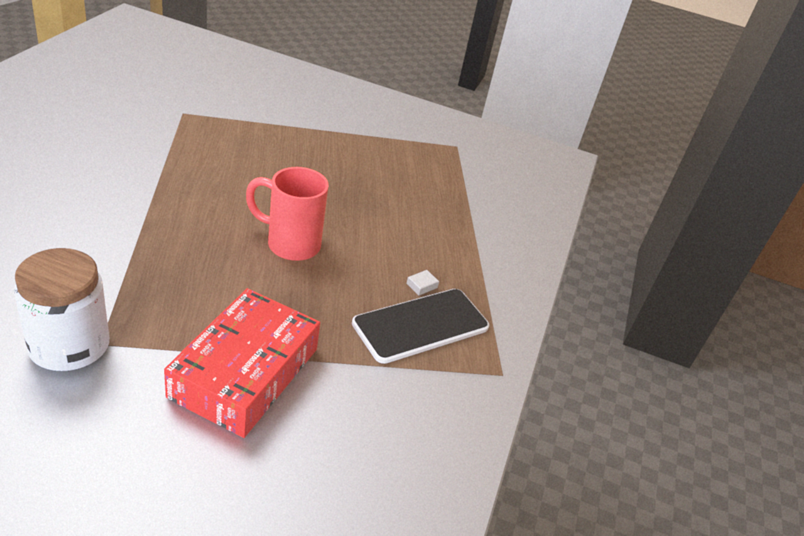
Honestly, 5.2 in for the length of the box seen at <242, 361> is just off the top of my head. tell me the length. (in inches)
5.7 in.
